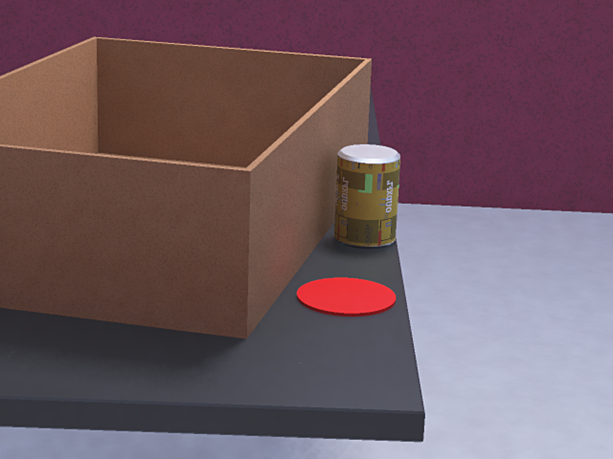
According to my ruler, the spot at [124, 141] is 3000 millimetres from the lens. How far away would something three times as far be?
9000 millimetres.
